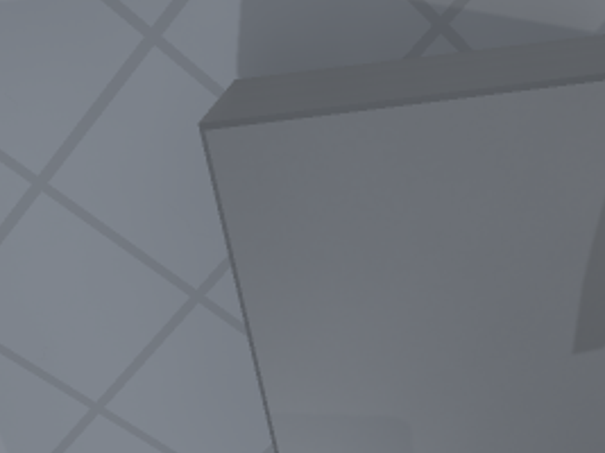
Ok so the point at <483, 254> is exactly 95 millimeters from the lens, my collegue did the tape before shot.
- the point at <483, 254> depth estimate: 95 millimeters
